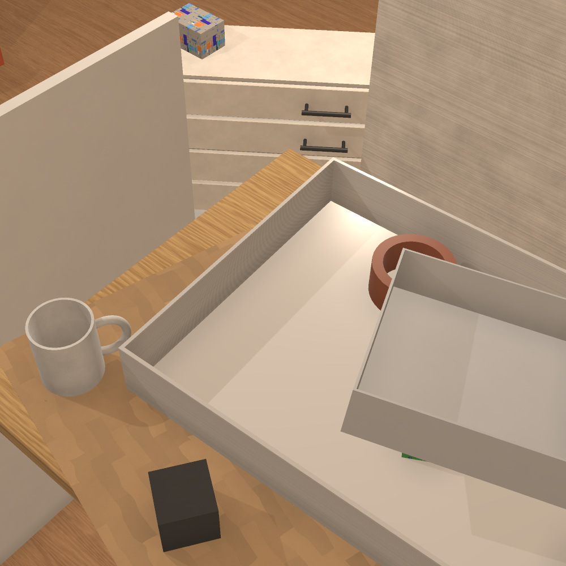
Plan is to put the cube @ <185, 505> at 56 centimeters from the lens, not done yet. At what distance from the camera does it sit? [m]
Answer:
Looks like 0.801 m.
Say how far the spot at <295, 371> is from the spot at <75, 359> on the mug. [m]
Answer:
Straight line: 0.246 m.
